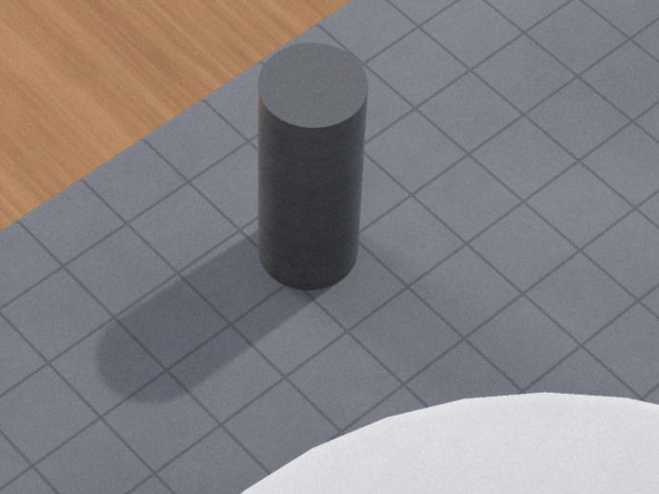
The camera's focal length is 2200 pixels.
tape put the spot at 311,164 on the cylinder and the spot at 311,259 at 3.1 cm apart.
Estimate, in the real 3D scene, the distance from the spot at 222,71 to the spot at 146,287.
About 71.6 cm.
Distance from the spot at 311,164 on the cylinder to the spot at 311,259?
3.1 cm.
